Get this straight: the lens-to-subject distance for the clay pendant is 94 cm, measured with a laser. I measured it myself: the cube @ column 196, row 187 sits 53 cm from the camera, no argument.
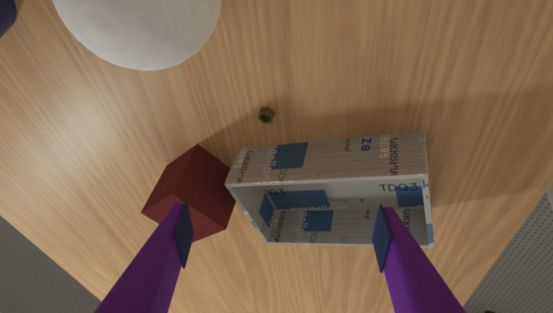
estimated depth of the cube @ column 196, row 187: 53 cm
